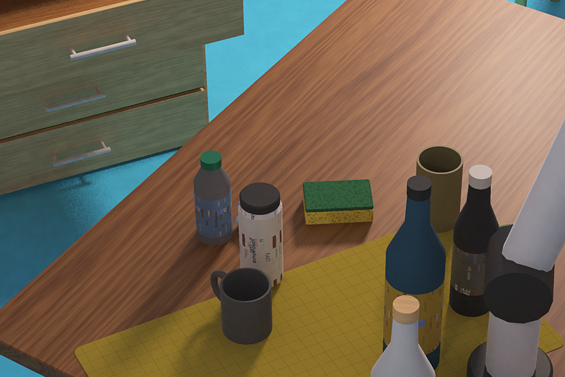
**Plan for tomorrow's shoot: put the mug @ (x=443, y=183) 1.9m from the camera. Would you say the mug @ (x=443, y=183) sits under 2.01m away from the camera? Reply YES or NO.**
NO

